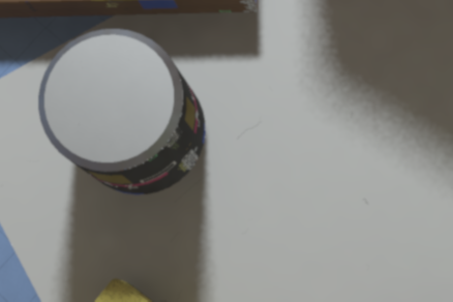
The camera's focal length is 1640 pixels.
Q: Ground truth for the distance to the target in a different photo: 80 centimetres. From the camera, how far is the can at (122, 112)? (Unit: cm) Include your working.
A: Physical size ≈ 7.2 cm
Endpoints: (81, 168), (167, 54)
Size in pixels = √((167 - 81)² + (168 - 54)²) = 143 px
Distance from the camera = focal length · physical size / size in pixels = 1640 · 7.2 / 143 = 82.6 cm
